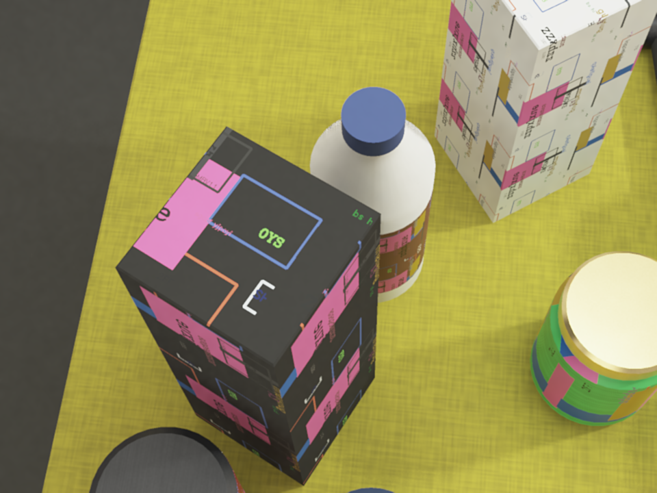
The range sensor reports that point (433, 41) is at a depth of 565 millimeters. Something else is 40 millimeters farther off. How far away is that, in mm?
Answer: 605
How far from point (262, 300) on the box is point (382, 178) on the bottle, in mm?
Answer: 109
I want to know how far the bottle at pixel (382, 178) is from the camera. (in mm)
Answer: 410
